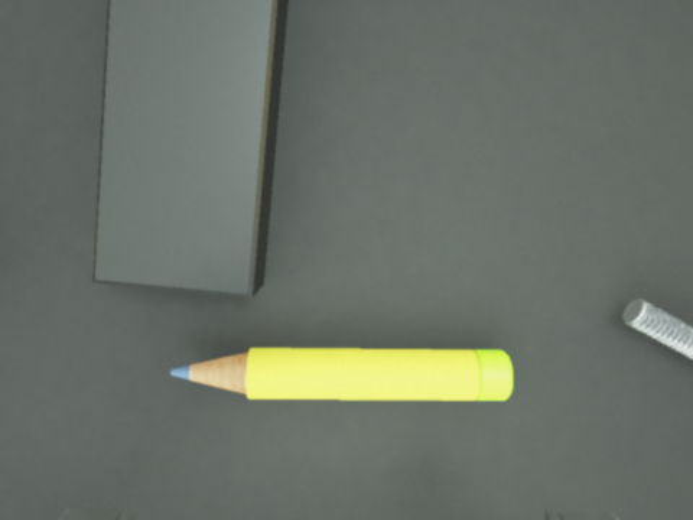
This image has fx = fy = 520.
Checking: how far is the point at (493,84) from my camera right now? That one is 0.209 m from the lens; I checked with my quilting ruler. 0.209 m
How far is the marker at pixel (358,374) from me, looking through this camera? 0.199 m
